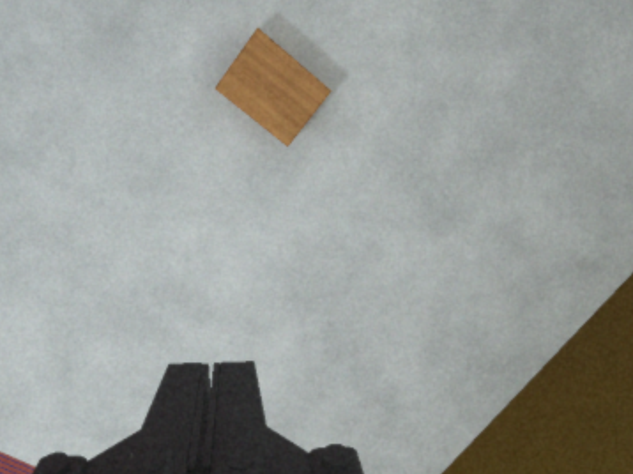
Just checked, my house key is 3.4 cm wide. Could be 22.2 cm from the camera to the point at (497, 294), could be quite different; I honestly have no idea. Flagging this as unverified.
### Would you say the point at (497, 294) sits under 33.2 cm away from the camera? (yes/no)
No.

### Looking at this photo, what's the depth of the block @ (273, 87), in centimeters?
35.8 cm.

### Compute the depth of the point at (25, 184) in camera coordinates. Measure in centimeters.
37.5 cm.

